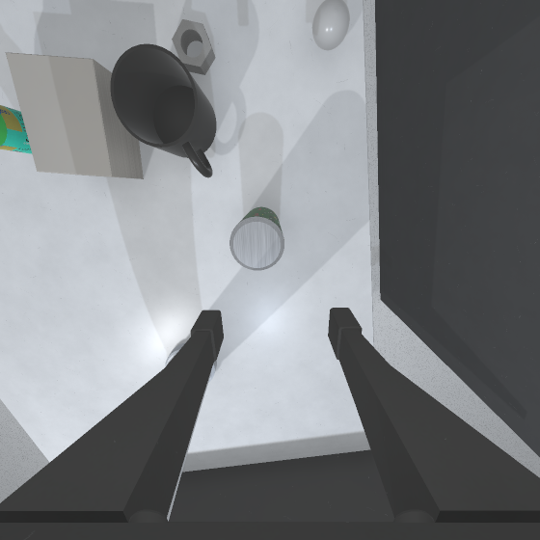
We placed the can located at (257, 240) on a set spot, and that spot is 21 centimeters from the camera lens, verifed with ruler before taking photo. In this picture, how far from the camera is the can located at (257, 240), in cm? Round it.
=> 21 centimeters
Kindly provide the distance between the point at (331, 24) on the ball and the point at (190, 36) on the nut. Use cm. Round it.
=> 16 centimeters
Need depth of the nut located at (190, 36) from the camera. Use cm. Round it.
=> 26 centimeters
